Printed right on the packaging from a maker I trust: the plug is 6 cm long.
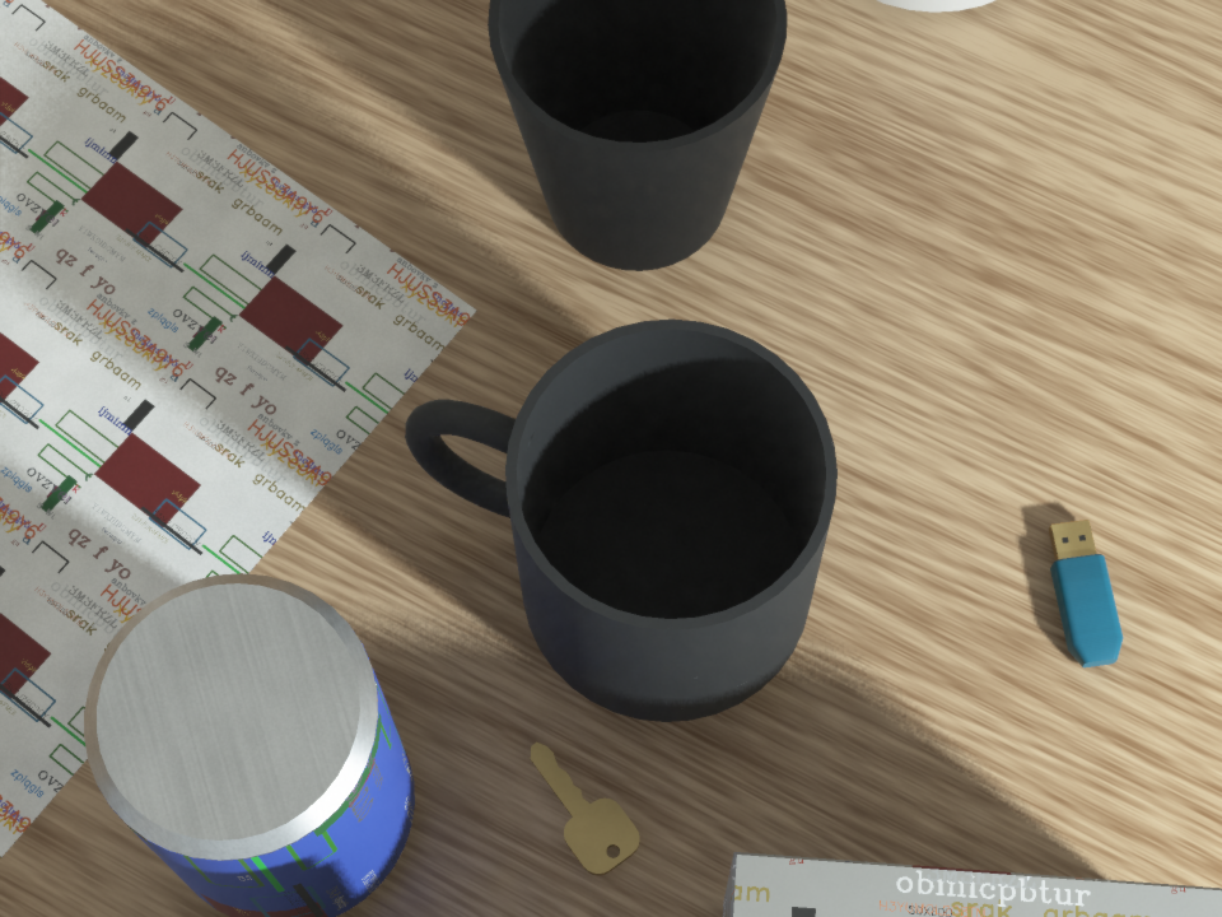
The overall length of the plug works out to 6 cm.
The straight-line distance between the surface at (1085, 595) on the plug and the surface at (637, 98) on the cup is 29 cm.
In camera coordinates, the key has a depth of 88 cm.
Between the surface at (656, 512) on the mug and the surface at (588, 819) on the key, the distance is 13 cm.
